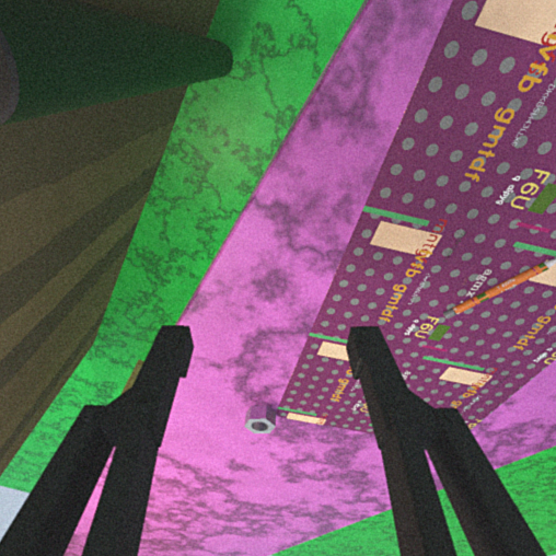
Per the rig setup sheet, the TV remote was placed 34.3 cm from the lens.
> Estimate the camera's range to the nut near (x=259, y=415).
41.6 cm
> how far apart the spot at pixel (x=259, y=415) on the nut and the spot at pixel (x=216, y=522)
52.8 cm
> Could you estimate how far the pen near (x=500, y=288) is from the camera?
28.7 cm
